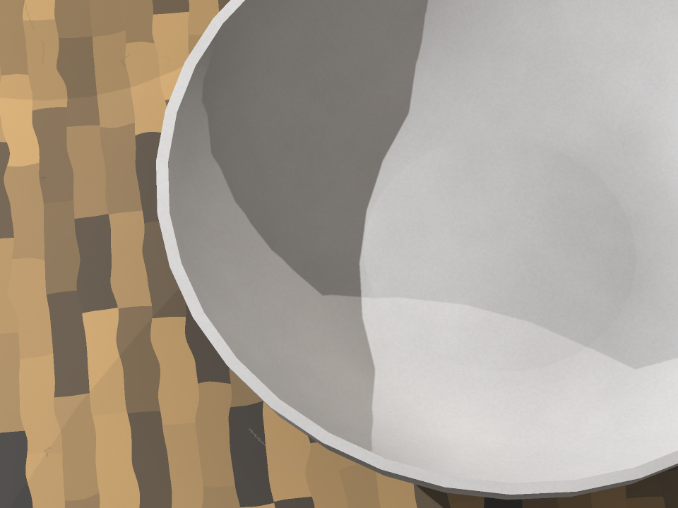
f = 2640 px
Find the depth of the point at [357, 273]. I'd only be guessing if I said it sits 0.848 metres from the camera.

0.685 metres.

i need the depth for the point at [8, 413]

0.668 metres.

